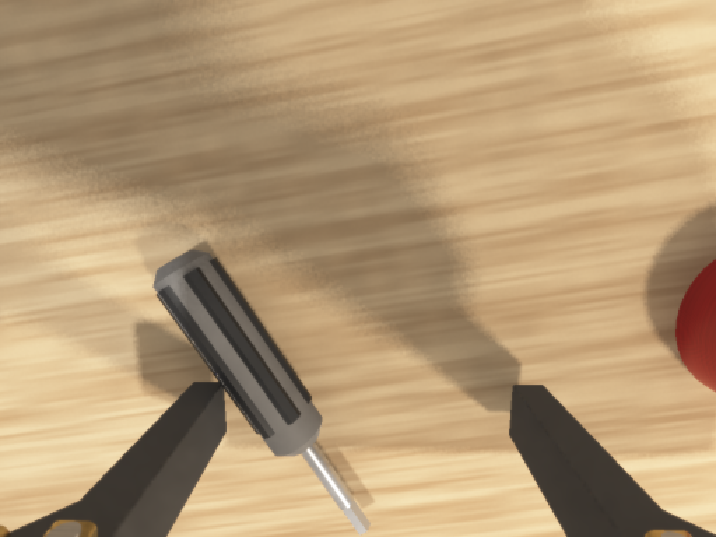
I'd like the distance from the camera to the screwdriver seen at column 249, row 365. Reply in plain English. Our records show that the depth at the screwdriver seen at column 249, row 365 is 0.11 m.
The screwdriver seen at column 249, row 365 is at a depth of 0.11 m.
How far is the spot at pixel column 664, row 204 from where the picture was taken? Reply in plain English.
The spot at pixel column 664, row 204 sits 0.114 m from the camera.
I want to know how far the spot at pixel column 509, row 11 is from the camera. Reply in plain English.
The range from the camera to the spot at pixel column 509, row 11 is 0.106 m.
